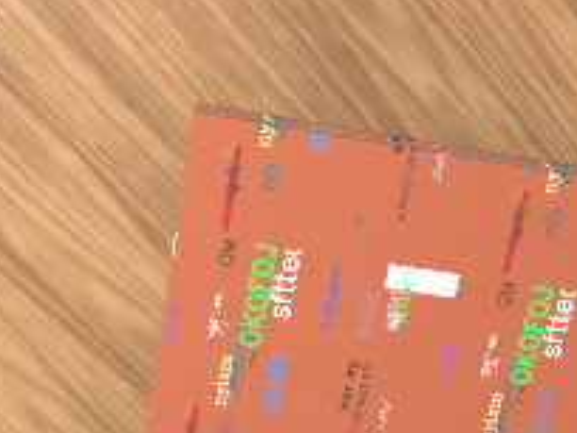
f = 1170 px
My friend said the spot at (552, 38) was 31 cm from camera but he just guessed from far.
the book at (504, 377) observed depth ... 38.2 cm
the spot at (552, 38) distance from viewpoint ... 35.2 cm
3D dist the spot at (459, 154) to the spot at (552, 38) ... 4.6 cm
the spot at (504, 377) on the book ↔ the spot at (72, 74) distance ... 16.8 cm
